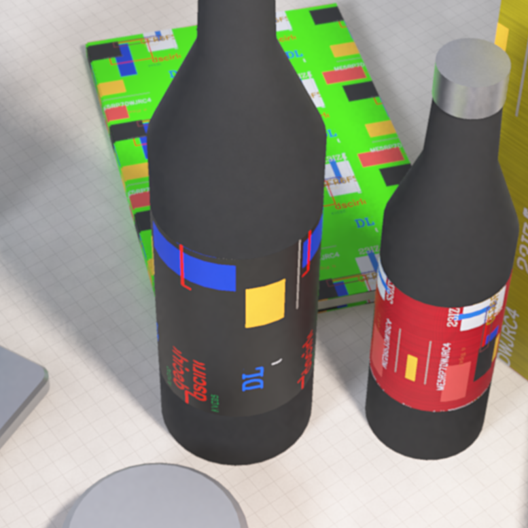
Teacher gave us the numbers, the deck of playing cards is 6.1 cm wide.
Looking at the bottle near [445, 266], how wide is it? 5.8 cm.
